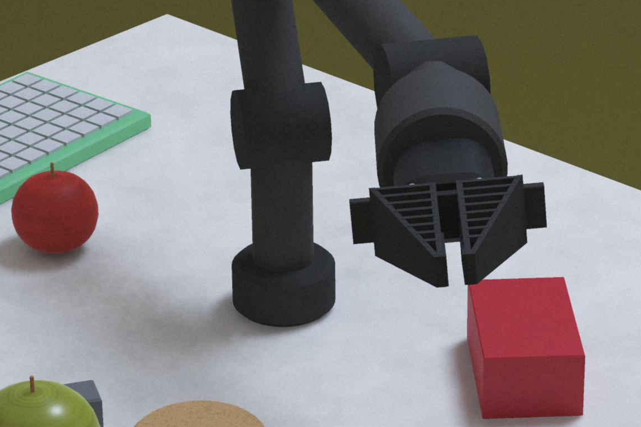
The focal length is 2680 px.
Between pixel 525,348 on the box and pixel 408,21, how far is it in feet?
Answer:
0.7 ft
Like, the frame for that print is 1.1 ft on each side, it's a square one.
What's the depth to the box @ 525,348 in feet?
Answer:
5.4 ft
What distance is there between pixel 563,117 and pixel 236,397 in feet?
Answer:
7.2 ft
